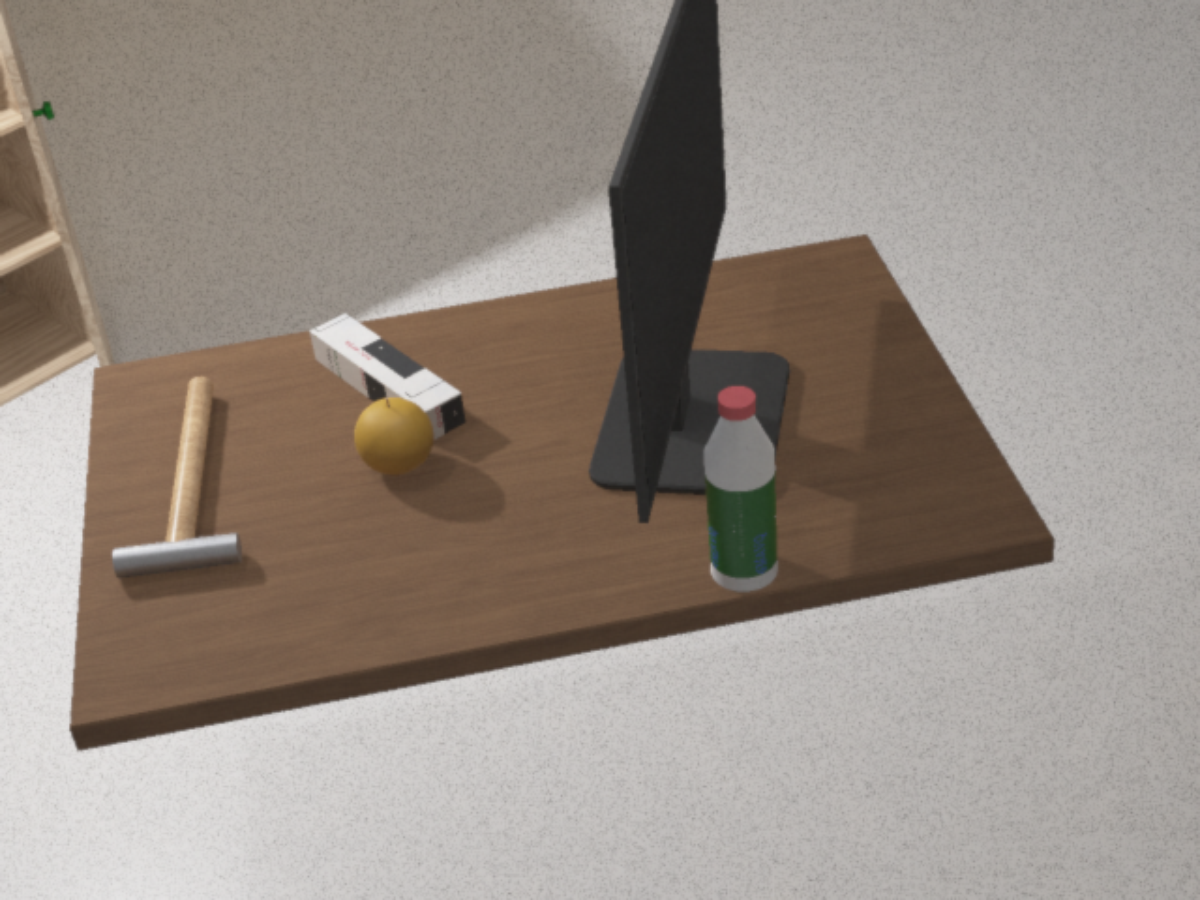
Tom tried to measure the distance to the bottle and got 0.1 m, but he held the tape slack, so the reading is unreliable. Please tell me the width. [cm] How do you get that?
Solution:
Depth ≈ 146.1 cm
Edges: (705, 491), (775, 487)
Size in pixels = √((775 − 705)² + (491 − 487)²) = 70 px
Focal length ≈ 1780 px
Actual size = depth × size in pixels ÷ focal length = 146.1 × 70 ÷ 1780 = 5.7 cm
